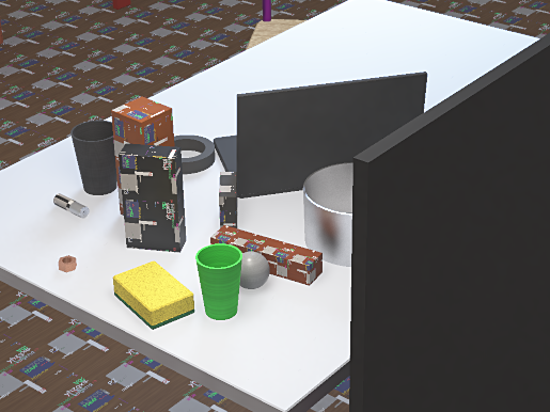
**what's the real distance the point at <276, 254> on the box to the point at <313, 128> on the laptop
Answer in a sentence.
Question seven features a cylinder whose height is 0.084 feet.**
The direct distance between the point at <276, 254> on the box and the point at <313, 128> on the laptop works out to 0.9 feet.

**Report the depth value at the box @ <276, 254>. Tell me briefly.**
Measured from the camera, the box @ <276, 254> is 6.2 feet away.

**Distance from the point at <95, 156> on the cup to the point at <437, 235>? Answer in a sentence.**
The 3D distance between the point at <95, 156> on the cup and the point at <437, 235> comes to 2.5 feet.

